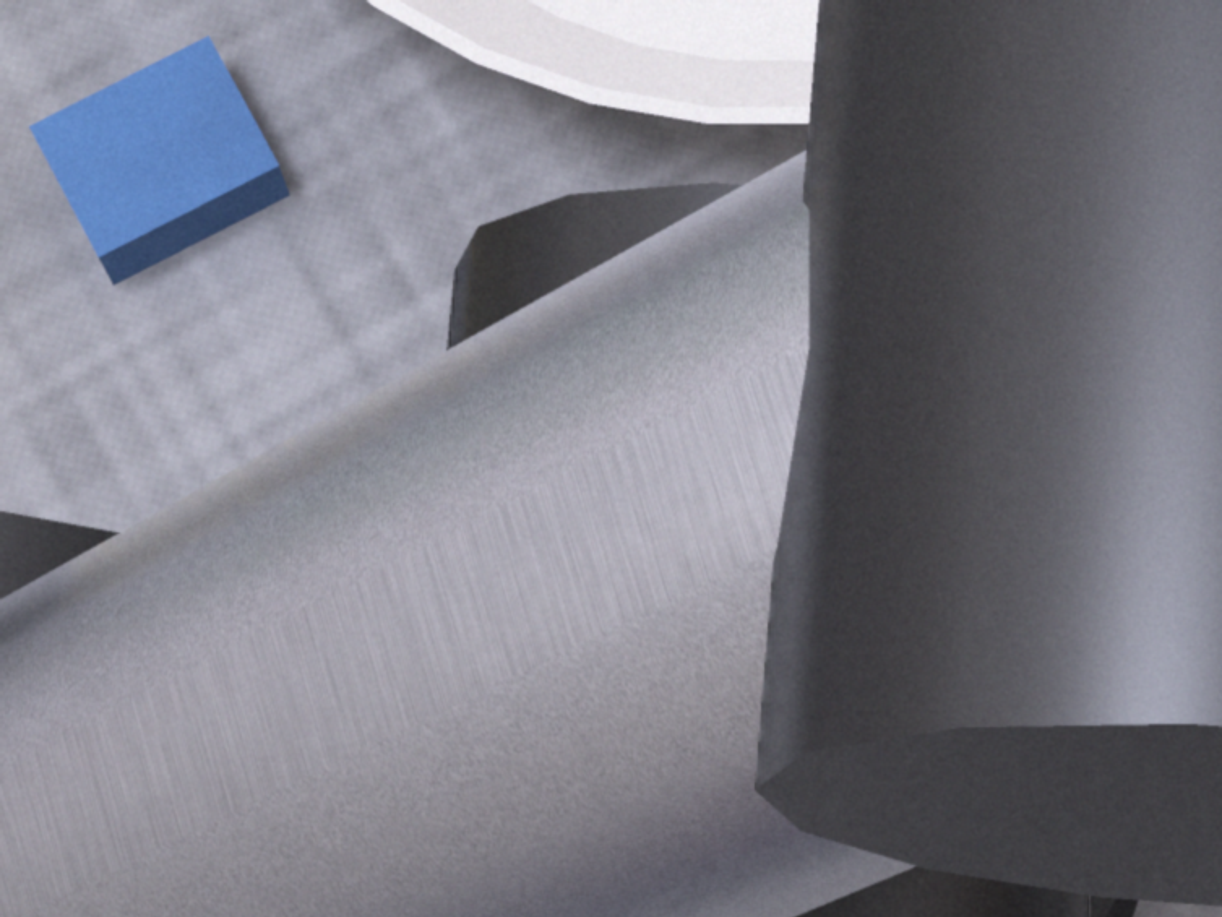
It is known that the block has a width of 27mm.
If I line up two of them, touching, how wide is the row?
54mm

